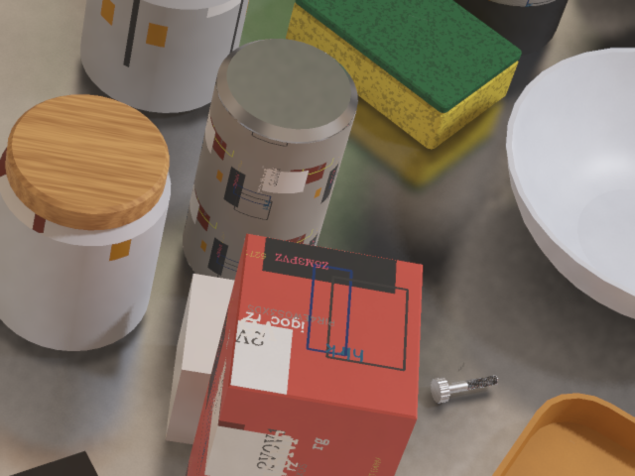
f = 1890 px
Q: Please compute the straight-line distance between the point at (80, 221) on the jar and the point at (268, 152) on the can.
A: 9.2 cm
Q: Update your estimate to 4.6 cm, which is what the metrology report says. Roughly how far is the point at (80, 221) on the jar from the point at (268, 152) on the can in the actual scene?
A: 4.6 cm
